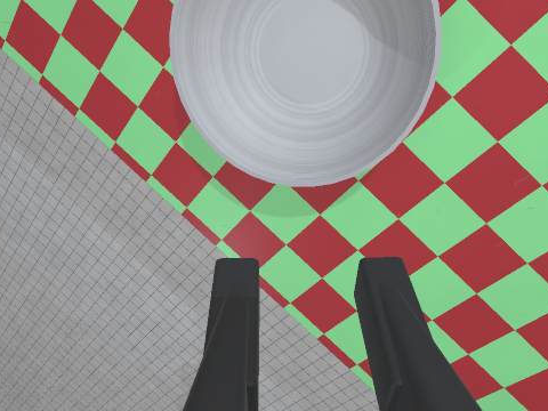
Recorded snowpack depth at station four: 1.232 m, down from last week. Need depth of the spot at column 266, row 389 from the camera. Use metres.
1.325 m
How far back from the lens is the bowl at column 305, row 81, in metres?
0.298 m
